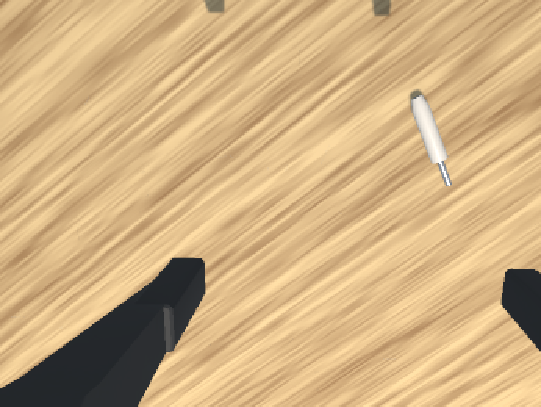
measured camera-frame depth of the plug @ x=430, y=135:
28.6 centimeters.
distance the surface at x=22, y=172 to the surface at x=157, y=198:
8.5 centimeters.
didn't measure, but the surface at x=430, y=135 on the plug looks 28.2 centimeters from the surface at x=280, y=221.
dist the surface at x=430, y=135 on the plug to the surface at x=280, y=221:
11 centimeters.
